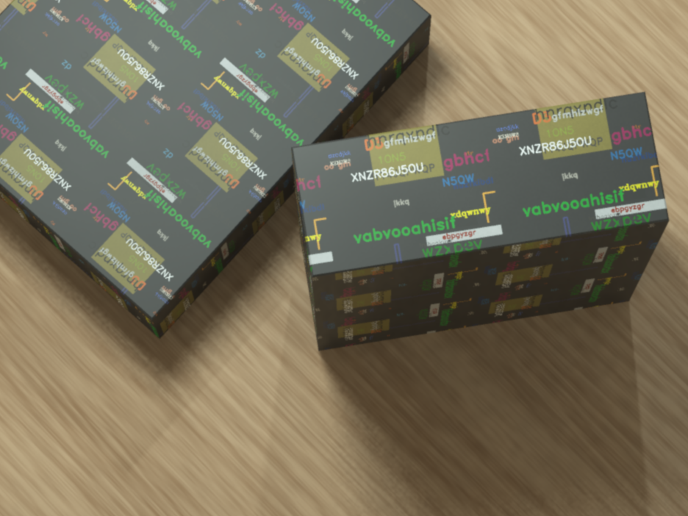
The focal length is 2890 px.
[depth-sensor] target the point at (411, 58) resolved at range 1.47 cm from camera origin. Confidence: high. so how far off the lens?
About 1.47 m, going by the photo. Is 1.47 cm a typo?
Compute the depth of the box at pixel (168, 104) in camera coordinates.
It's roughly 1.42 m from the lens.
